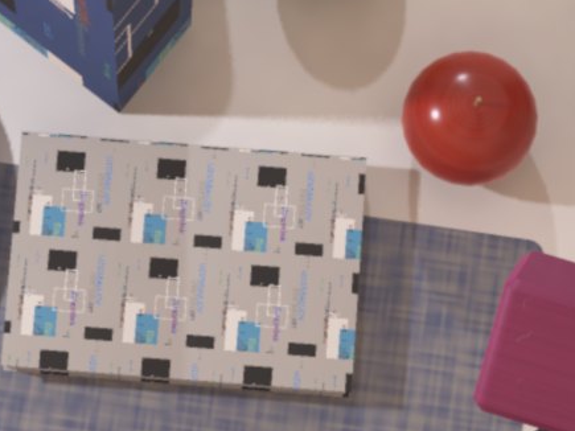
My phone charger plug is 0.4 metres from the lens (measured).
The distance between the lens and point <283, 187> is 1.4 metres.
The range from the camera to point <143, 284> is 1.4 metres.
